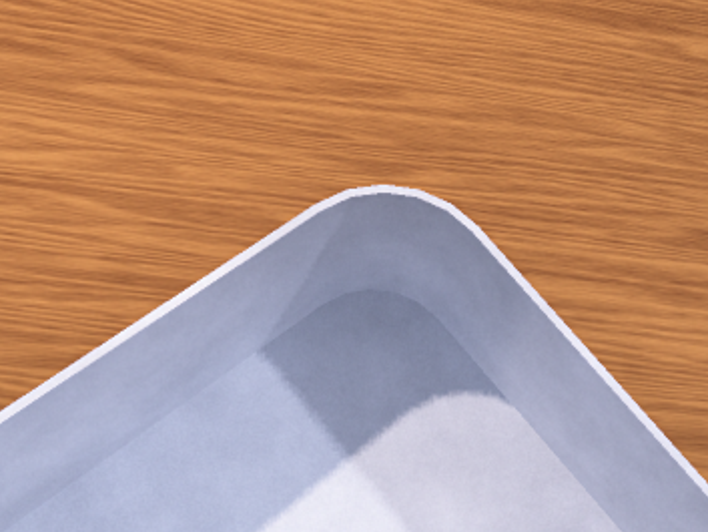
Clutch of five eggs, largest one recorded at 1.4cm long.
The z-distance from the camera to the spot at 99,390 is 26cm.
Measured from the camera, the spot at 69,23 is 39.6cm away.
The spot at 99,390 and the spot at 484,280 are 13cm apart.
